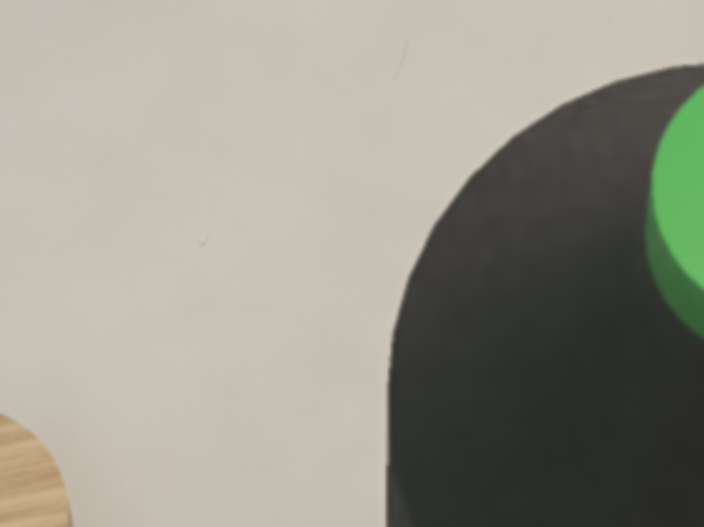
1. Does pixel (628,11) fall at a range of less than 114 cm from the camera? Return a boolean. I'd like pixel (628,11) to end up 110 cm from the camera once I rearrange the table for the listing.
true
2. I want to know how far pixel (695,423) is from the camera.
It's roughly 56.9 cm from the lens.
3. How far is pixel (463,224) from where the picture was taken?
That's 61.7 cm.
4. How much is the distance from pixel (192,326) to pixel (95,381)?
1.9 cm or so.
